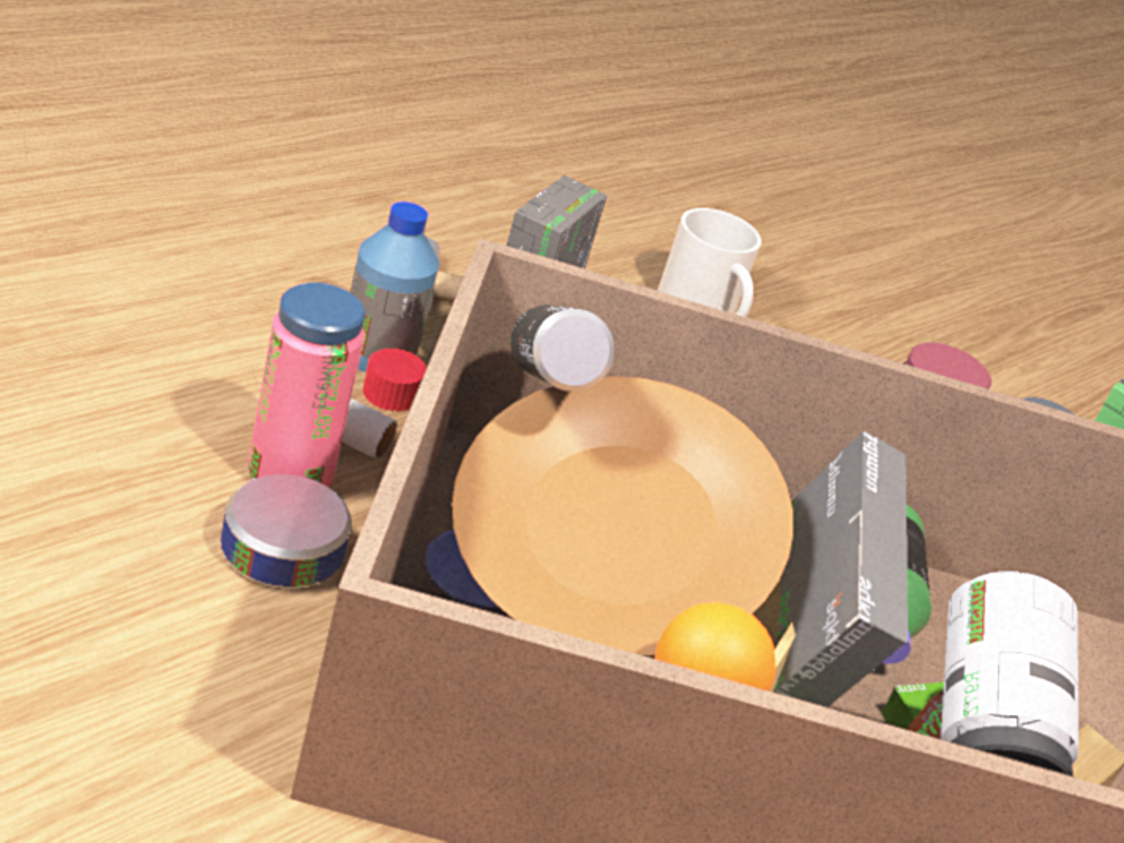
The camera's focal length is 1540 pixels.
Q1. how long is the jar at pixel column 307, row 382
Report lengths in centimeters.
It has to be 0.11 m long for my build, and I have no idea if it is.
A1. 13.8

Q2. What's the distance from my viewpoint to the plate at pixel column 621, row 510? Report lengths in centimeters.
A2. 102.2

